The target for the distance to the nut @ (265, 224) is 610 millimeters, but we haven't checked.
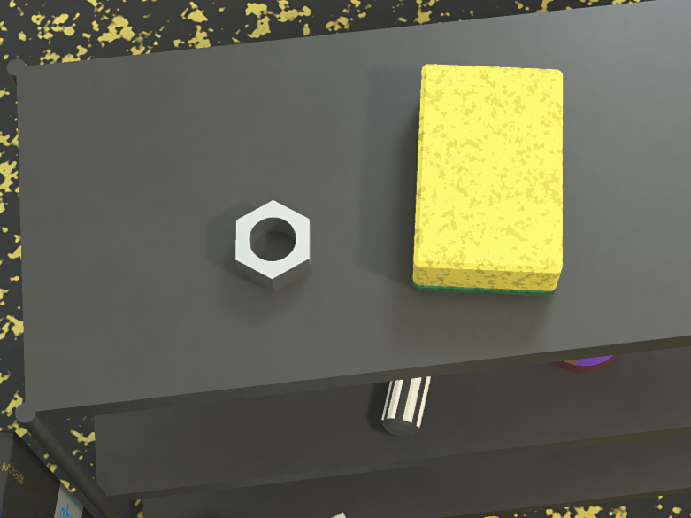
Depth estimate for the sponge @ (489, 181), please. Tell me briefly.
Roughly 658 millimeters.

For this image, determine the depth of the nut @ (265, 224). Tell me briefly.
About 674 millimeters.

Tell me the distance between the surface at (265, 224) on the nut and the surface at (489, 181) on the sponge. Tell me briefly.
The distance is about 102 millimeters.

